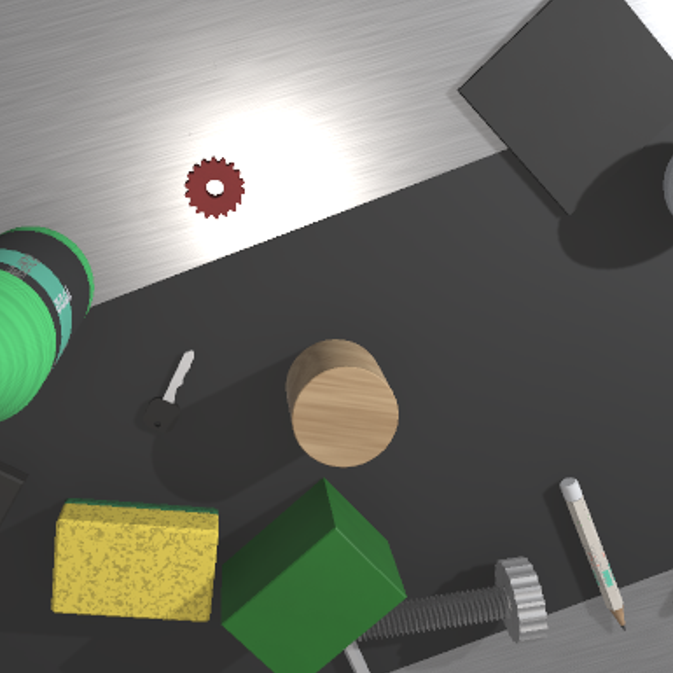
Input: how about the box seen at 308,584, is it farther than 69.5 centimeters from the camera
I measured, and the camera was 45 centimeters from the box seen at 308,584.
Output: No.
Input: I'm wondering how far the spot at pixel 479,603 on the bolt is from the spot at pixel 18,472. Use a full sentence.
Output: The segment joining the spot at pixel 479,603 on the bolt and the spot at pixel 18,472 has a length of 27.3 centimeters.
